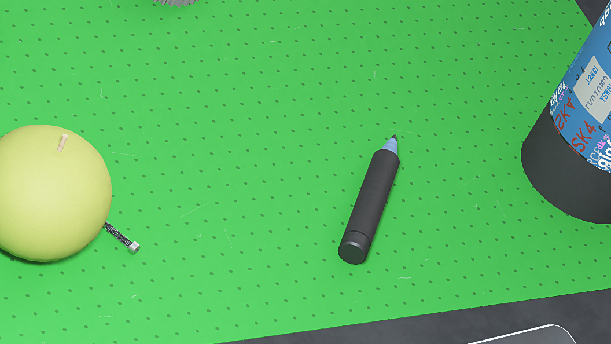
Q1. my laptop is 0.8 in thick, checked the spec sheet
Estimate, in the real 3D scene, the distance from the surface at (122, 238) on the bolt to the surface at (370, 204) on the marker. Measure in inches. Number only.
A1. 5.6

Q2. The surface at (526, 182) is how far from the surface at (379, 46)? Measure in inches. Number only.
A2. 4.8

